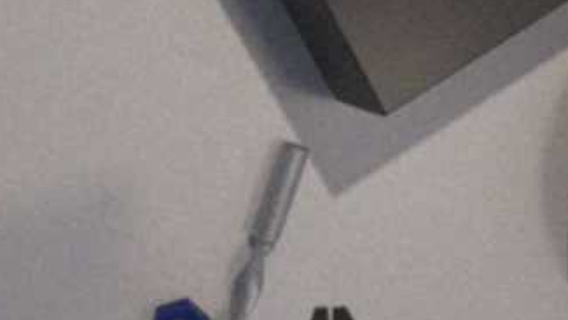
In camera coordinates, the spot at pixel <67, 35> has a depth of 21.4 cm.
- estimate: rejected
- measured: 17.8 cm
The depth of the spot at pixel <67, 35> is 17.8 cm.
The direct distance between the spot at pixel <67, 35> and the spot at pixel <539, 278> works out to 16.3 cm.
